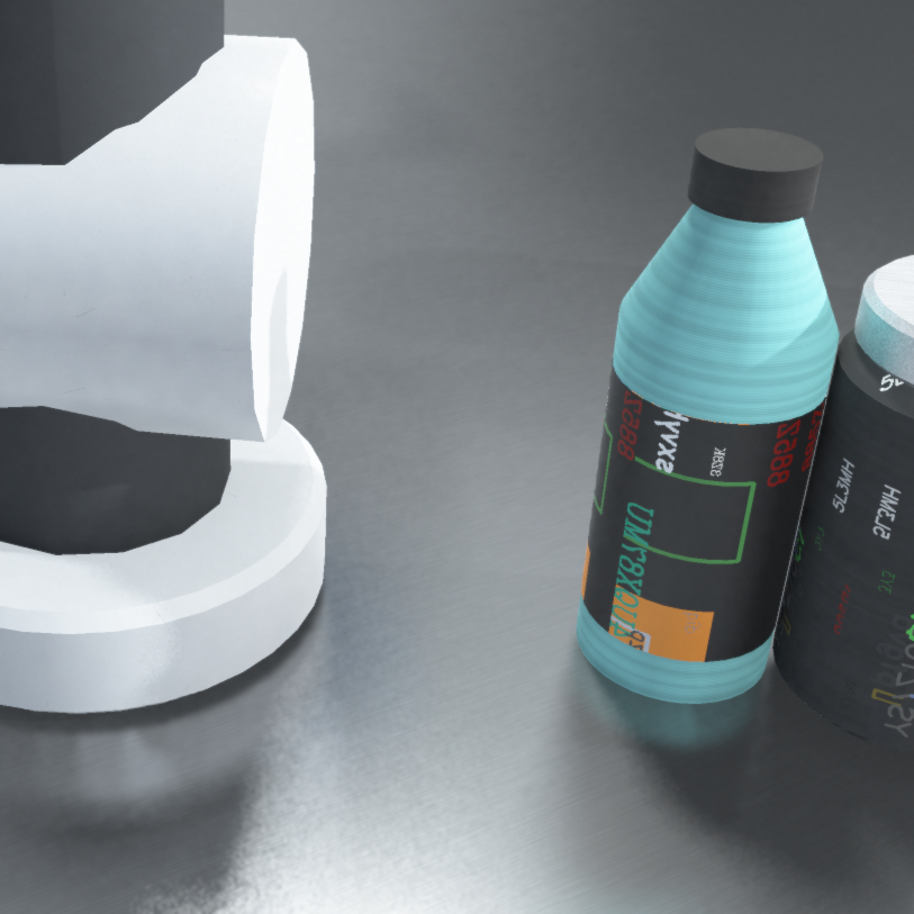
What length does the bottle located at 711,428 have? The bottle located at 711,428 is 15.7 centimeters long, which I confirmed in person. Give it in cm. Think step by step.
Real span = 15.7 cm (as stated)
So the length is 15.7 cm.
